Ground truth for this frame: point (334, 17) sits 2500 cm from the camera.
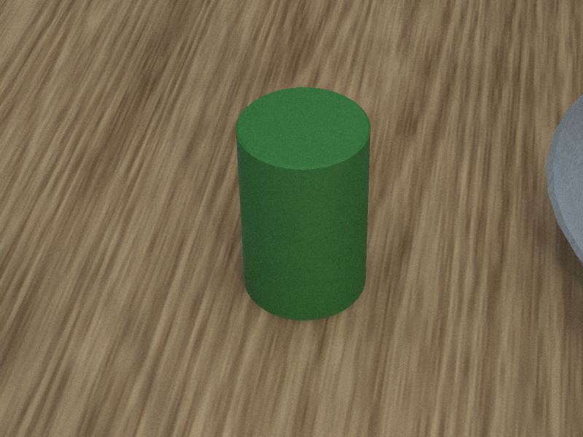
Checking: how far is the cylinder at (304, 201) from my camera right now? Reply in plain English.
Around 51.8 cm.
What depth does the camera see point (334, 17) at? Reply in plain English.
Roughly 75 cm. The 2500 cm figure must have the wrong number or unit.
